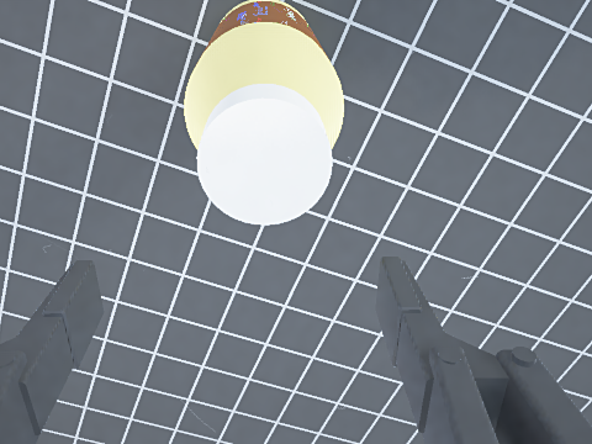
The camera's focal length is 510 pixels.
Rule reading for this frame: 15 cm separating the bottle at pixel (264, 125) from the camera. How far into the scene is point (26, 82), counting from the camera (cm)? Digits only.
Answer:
31.7
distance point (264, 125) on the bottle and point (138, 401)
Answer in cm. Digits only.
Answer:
38.3
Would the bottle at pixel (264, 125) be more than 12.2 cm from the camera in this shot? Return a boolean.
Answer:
True
